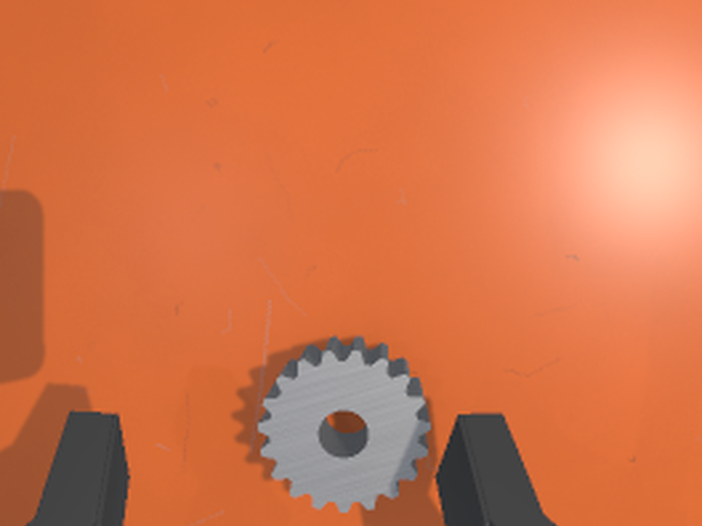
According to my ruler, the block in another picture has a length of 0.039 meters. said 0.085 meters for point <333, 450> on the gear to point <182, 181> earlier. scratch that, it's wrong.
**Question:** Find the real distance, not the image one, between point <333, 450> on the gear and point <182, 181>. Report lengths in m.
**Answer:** 0.072 meters.

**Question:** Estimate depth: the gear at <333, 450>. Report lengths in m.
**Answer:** 0.152 meters.

